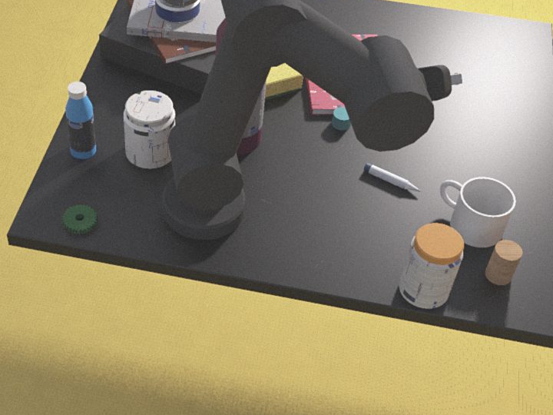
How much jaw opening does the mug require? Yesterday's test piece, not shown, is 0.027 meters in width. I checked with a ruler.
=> 0.1 meters
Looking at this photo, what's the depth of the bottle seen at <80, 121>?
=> 1.58 meters
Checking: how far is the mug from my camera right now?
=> 1.56 meters
